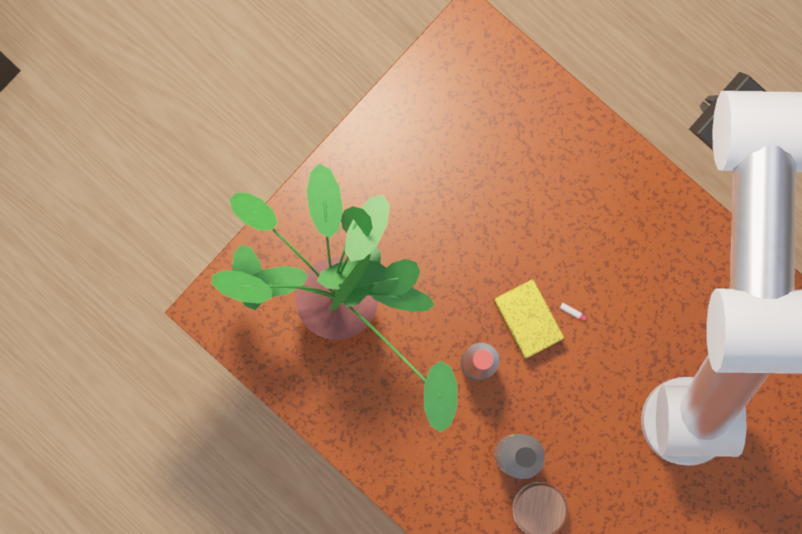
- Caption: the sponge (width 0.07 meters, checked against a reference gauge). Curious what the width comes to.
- 0.07 meters
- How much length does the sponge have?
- 0.1 meters
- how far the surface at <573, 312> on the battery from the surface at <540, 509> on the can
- 0.32 meters
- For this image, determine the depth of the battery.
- 2.24 meters
